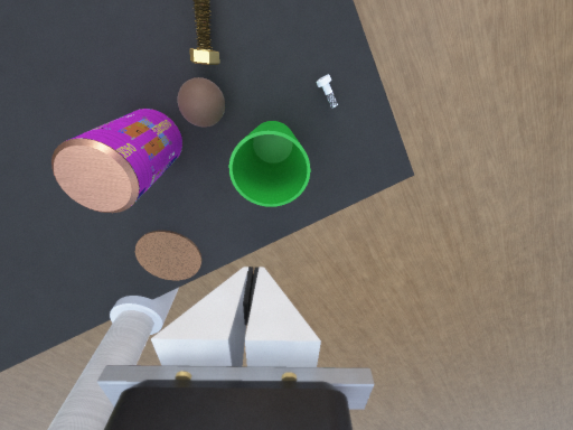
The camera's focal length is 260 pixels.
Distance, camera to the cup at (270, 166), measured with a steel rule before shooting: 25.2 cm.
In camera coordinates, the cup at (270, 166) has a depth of 25.2 cm.
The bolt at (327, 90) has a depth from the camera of 21.7 cm.
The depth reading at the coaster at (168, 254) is 31.8 cm.
